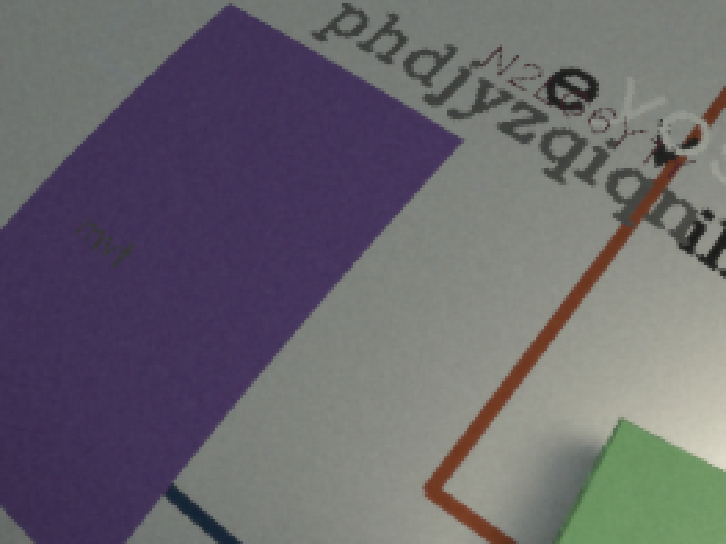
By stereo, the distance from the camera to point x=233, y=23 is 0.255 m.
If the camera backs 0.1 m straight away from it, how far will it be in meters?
0.355 m

